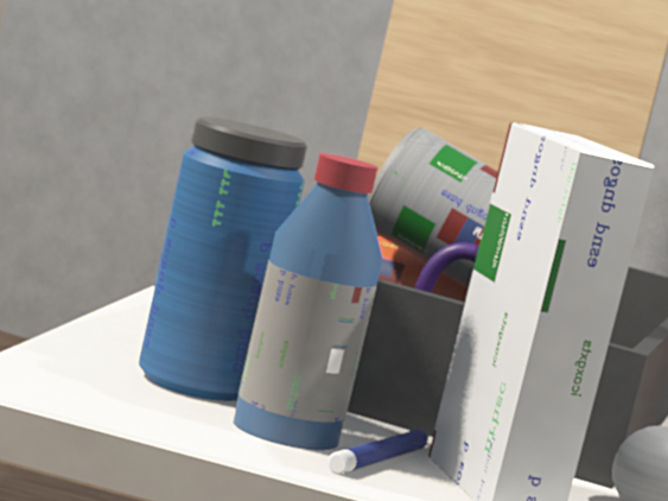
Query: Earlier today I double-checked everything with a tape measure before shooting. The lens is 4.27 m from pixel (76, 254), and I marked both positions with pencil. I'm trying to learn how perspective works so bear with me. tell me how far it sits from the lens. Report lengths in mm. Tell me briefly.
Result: It's 4270 millimeters, as stated.
